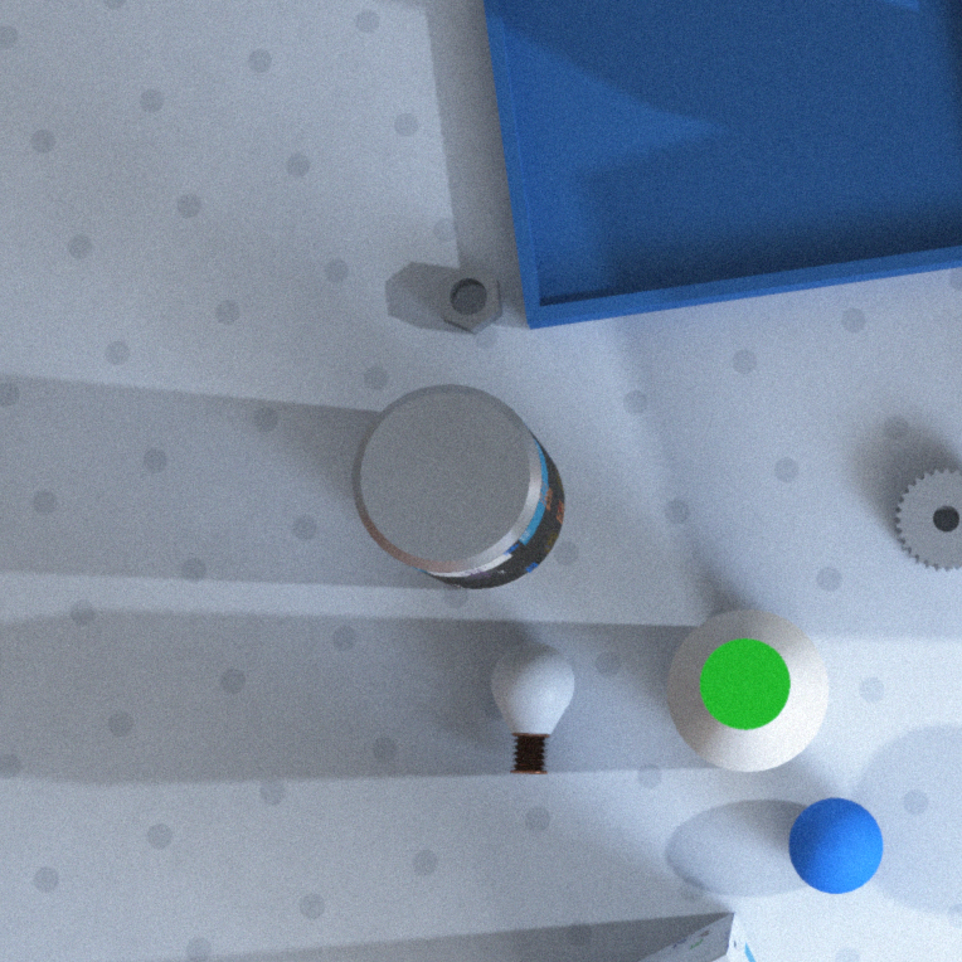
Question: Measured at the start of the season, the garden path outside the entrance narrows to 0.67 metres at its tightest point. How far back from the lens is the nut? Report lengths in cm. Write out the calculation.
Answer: Actual span: about 2.8 cm
Edge pixels: (444, 318), (497, 280)
Apparent span = sqrt((497 - 444)^2 + (318 - 280)^2) = 65 px
Focal length: about 2240 px
Depth = focal length * actual span / apparent span = 2240 * 2.8 / 65 = 96.5 cm
